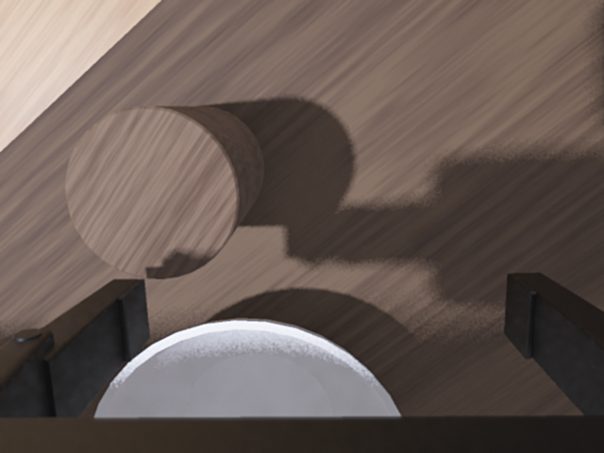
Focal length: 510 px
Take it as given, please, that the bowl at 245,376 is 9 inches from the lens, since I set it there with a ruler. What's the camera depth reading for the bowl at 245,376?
9 inches from the camera.
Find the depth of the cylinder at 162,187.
That's 6 inches.
